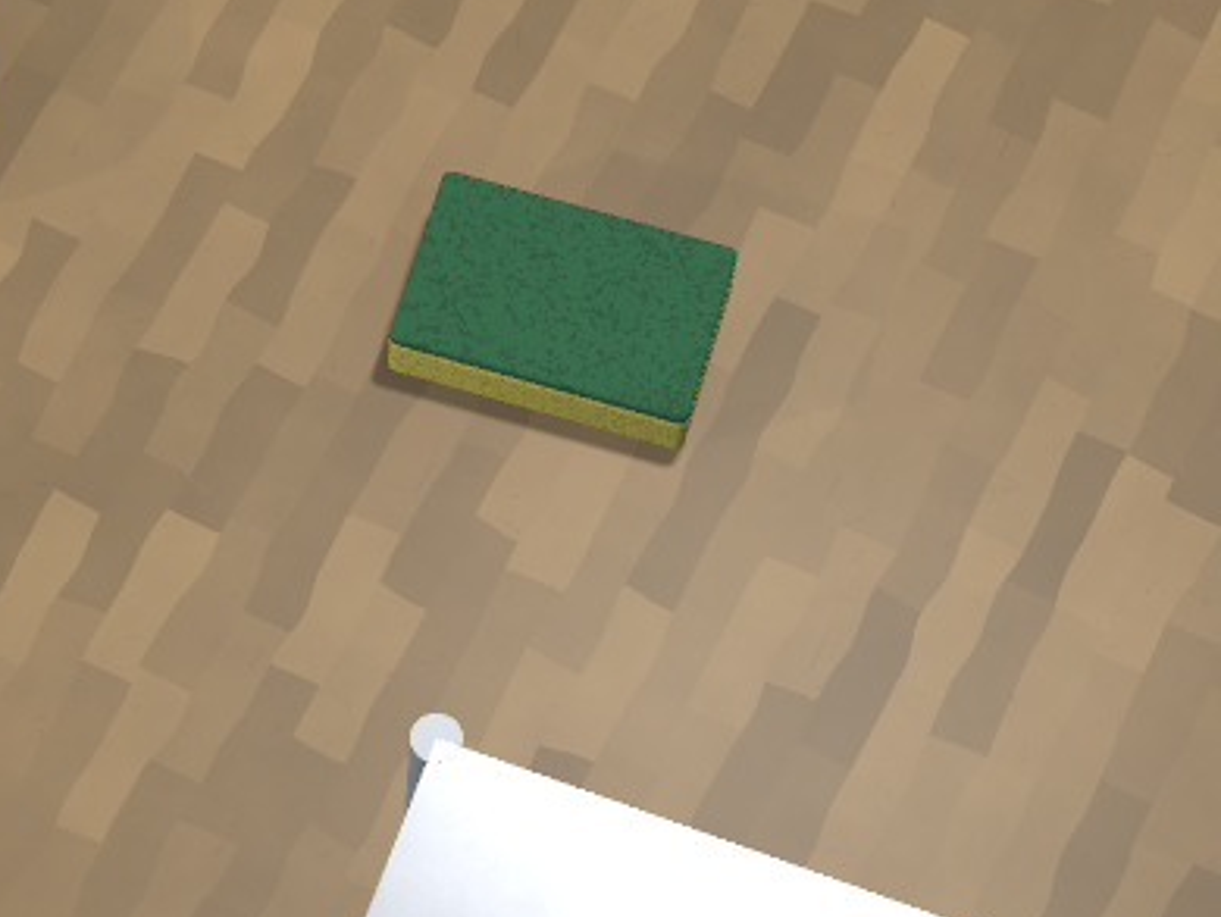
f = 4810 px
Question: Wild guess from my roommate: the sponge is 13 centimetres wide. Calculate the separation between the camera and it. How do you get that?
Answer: True size ~ 7.6 cm
Edge pixels: (533, 409), (588, 210)
Apparent size = sqrt((588 - 533)**2 + (409 - 210)**2) = 206 px
Distance = focal length * true size / apparent size = 4810 * 7.6 / 206 = 177.5 cm
